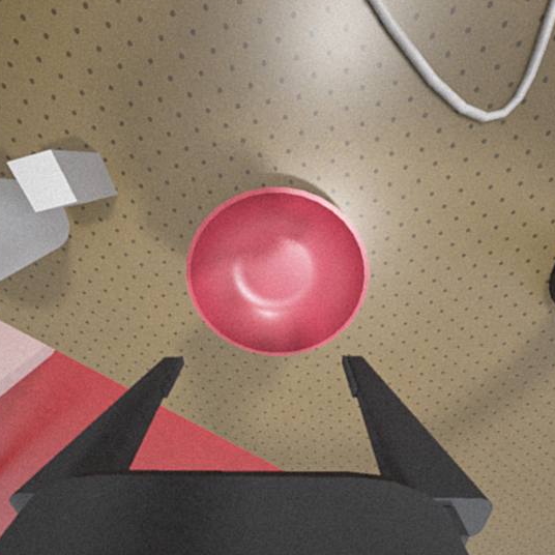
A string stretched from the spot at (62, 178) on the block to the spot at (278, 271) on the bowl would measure 0.15 meters.
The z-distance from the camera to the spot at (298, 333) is 0.22 meters.
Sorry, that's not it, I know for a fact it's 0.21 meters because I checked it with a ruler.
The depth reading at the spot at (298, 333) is 0.21 meters.
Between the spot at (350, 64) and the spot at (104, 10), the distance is 0.14 meters.
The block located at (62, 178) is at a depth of 0.15 meters.
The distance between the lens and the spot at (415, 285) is 0.21 meters.
